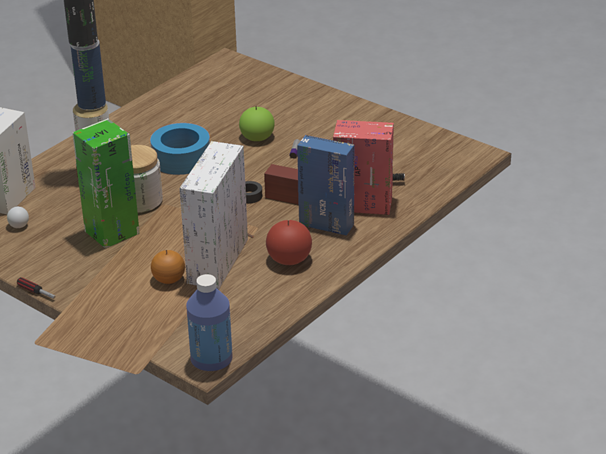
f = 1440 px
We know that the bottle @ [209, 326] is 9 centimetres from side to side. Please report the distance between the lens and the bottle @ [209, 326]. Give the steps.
Physical size ≈ 9.0 cm (given)
Edge pixels: (187, 324), (230, 321)
Size in the image = √((230 − 187)² + (324 − 321)²) = 43 px
Distance from the camera = focal length × physical size / size in the image = 1440 × 9.0 / 43 = 301.4 cm
